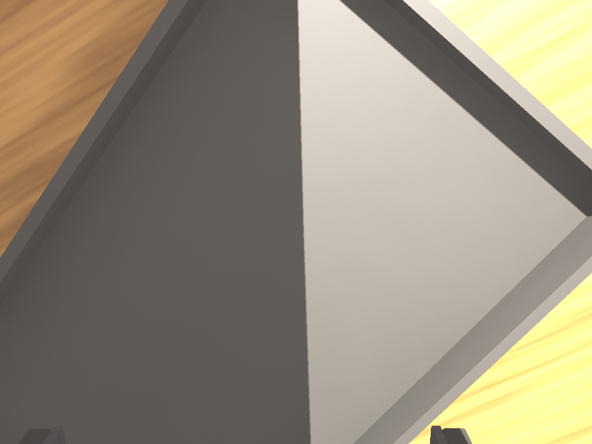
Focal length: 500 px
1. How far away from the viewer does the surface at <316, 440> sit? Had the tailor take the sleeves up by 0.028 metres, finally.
About 0.255 metres
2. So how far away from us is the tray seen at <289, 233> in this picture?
About 0.223 metres
